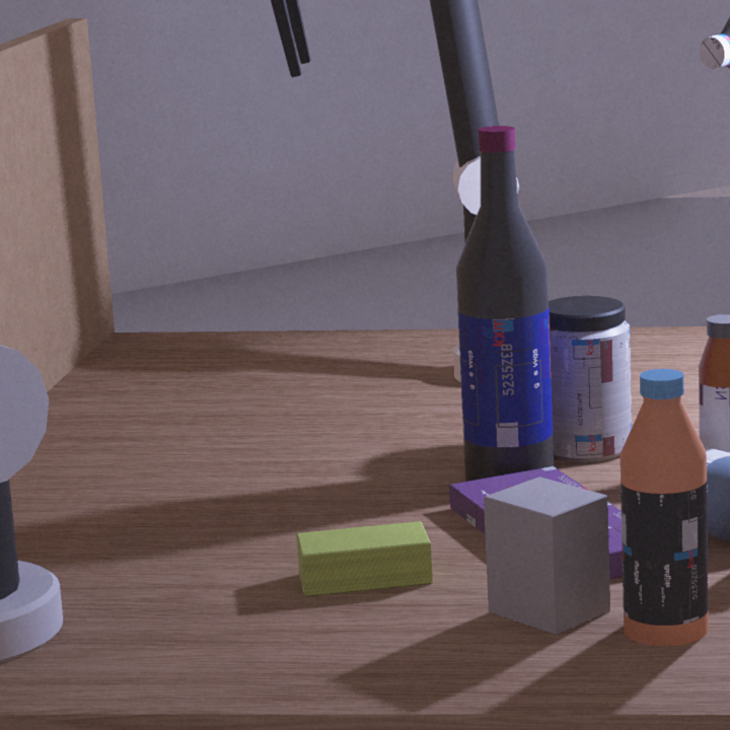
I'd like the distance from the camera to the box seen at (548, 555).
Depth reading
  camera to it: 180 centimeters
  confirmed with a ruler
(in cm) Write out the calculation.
Distance from the camera = 180.0 cm (your figure)
There's nothing to calculate: the depth is 180.0 cm.
